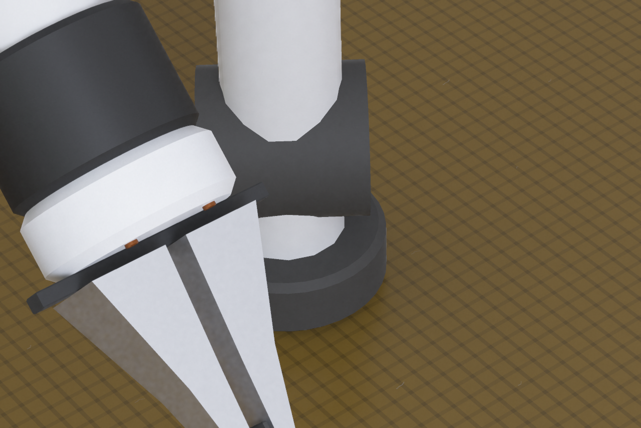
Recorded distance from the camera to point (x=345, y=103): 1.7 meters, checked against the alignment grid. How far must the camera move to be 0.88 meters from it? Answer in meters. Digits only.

0.82

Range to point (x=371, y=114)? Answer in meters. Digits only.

1.97

